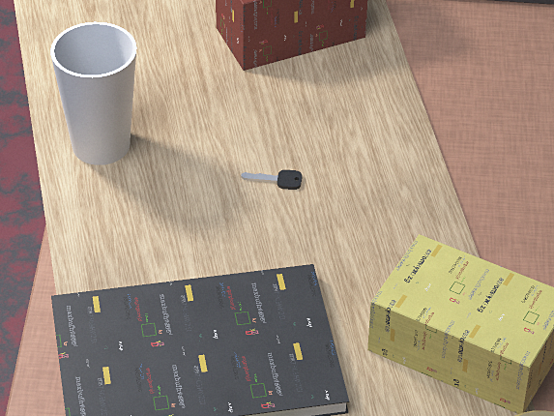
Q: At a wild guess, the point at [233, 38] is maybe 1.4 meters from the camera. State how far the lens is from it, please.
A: approx. 1.68 meters
